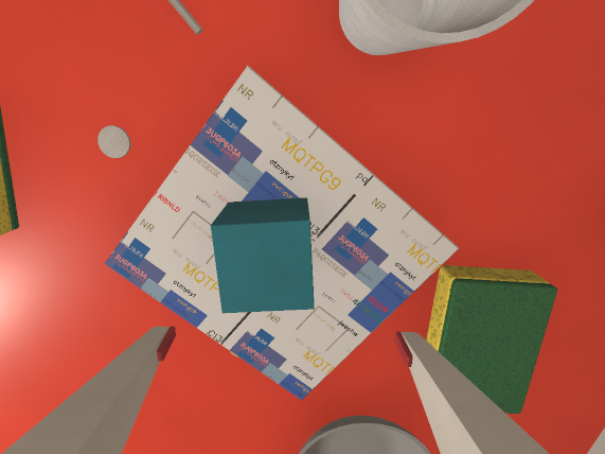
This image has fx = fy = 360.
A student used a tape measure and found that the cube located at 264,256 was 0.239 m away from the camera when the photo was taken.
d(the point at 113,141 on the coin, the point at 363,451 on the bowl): 0.427 m
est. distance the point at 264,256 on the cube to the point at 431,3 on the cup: 0.227 m
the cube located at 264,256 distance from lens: 0.239 m
